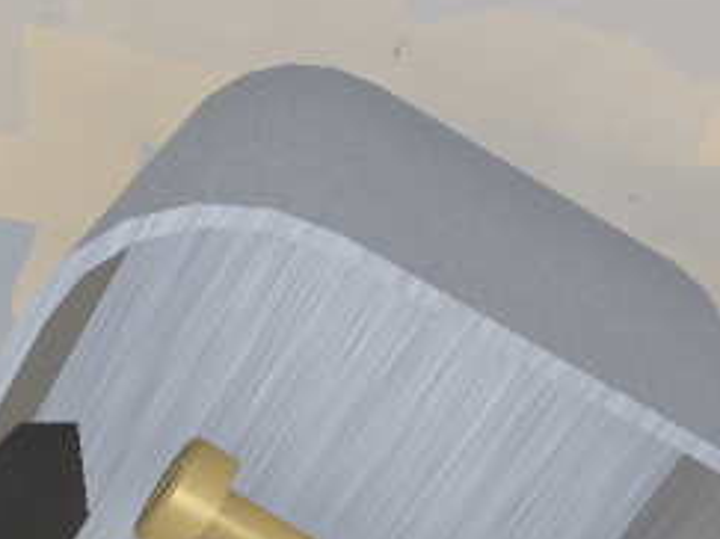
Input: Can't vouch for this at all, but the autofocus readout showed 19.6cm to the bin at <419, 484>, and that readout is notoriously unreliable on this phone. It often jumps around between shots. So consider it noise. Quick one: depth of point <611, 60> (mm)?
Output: roughly 218 millimeters
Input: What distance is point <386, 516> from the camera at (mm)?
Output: roughly 252 millimeters
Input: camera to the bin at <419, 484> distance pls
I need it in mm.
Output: roughly 249 millimeters
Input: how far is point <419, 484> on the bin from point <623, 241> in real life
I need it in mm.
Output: roughly 68 millimeters
